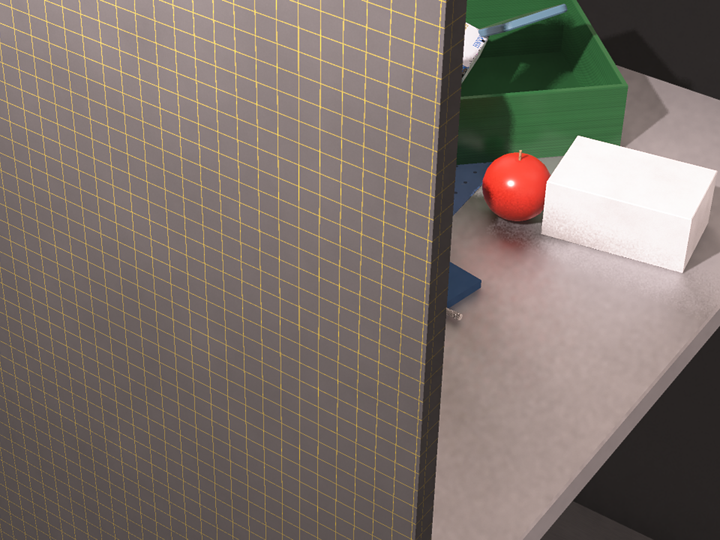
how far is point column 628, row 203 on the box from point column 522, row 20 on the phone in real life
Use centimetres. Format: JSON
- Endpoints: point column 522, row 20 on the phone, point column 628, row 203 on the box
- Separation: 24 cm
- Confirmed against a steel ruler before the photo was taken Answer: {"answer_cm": 24}
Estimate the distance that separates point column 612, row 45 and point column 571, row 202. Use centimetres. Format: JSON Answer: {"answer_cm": 61.7}
